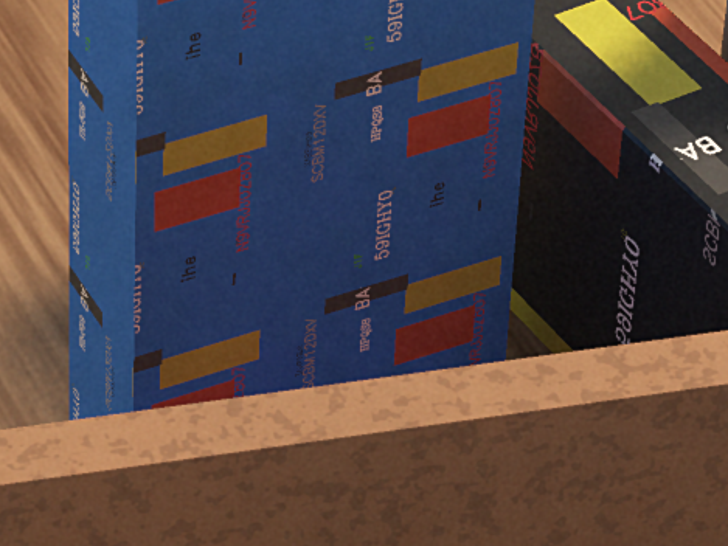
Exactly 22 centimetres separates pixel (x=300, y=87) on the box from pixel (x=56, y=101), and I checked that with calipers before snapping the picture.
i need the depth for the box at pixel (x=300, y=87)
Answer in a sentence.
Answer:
Relative to the camera, the box at pixel (x=300, y=87) sits at a depth of 106 centimetres.
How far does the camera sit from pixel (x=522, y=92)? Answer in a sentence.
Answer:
In camera coordinates, pixel (x=522, y=92) has a depth of 109.8 centimetres.
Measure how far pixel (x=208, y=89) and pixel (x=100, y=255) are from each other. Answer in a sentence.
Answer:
Between pixel (x=208, y=89) and pixel (x=100, y=255), the distance is 6.7 centimetres.
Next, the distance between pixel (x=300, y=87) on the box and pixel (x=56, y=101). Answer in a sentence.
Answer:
Measured in 3D, the distance from pixel (x=300, y=87) on the box to pixel (x=56, y=101) is 22 centimetres.
